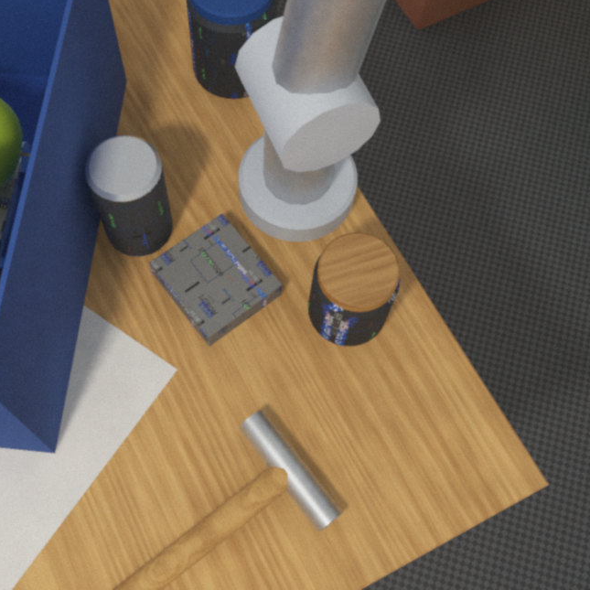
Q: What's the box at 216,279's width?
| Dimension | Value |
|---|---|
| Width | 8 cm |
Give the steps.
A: True span = 8.0 cm (your figure)
So the width is 8.0 cm.
